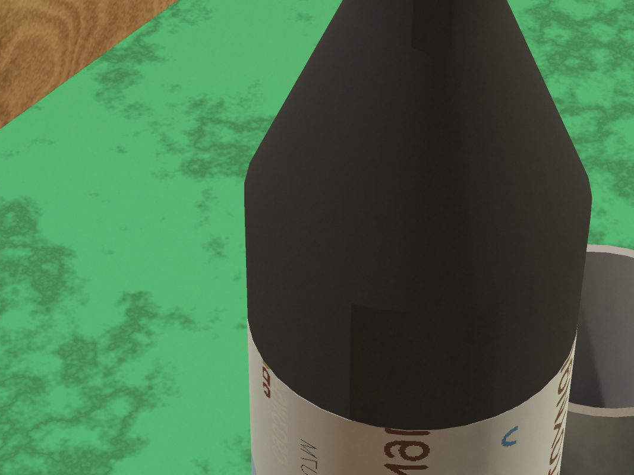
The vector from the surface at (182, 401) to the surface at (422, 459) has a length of 214 millimetres.
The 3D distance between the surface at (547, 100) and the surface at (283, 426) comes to 98 millimetres.
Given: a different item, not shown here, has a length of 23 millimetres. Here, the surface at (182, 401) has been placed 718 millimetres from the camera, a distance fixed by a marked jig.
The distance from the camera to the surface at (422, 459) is 496 millimetres.
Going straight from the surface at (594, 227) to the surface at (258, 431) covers 287 millimetres.
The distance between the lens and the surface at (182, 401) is 718 millimetres.
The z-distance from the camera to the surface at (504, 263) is 463 millimetres.
